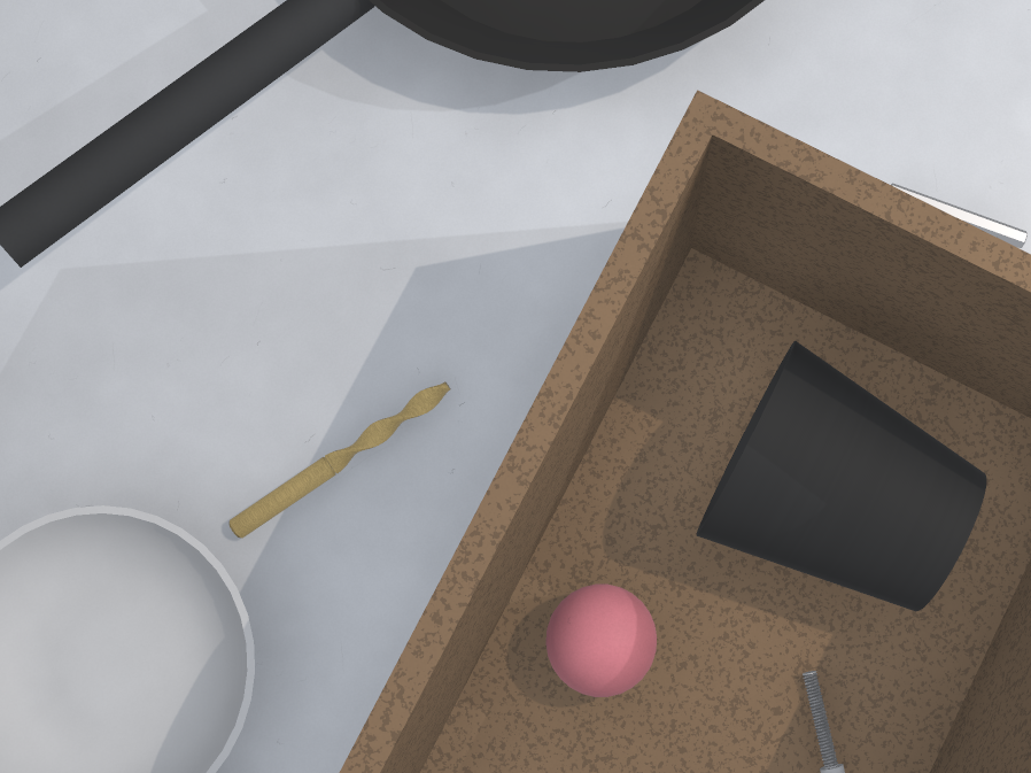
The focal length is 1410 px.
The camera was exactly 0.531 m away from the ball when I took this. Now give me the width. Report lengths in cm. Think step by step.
Depth ≈ 53.1 cm (your figure)
Opposite edges: (545, 640), (656, 640)
Apparent size = 656 − 545 = 111 px
Physical size = depth × apparent size / focal length = 53.1 × 111 / 1410 = 4.2 cm
